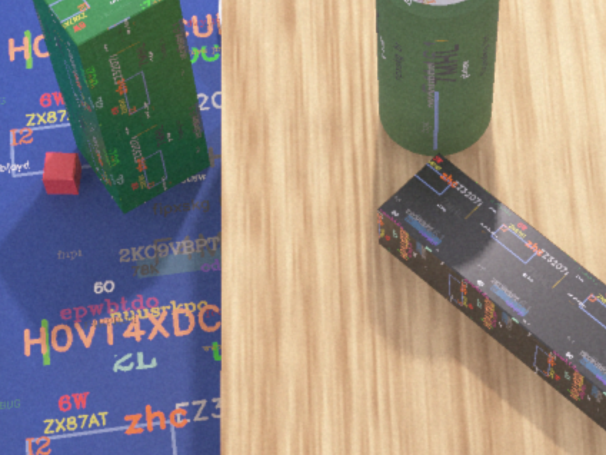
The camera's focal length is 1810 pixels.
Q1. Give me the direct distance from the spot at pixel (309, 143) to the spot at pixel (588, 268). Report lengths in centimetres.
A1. 16.3 cm

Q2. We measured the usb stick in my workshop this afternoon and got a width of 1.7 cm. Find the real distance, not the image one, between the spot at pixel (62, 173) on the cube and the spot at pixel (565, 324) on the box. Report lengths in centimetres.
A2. 50 cm

